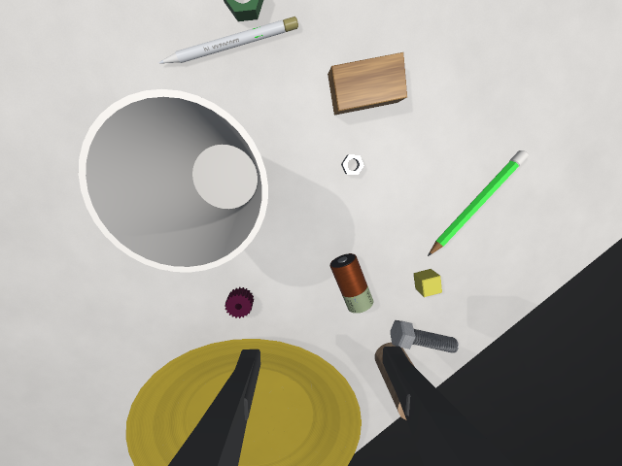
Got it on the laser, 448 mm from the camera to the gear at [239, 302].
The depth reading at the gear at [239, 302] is 448 mm.
